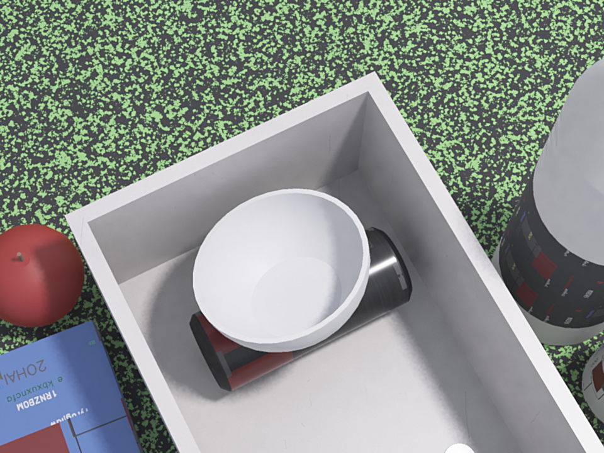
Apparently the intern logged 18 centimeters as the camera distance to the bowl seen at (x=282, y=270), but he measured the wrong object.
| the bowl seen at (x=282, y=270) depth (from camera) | 74.9 centimeters |
